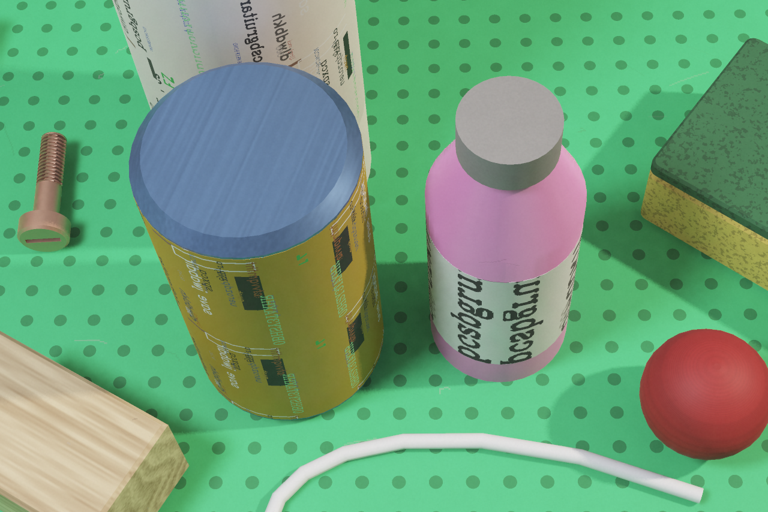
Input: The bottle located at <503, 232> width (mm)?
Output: About 47 mm
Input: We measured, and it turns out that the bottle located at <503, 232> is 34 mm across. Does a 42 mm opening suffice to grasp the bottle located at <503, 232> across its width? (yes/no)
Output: Yes
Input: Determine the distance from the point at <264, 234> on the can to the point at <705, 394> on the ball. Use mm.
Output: About 111 mm
